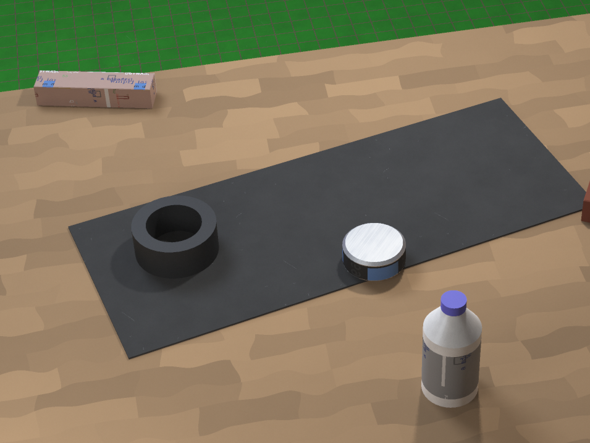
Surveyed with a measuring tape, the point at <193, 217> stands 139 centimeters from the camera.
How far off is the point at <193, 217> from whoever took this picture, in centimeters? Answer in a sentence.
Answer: The camera depth at the point at <193, 217> is 139 centimeters.
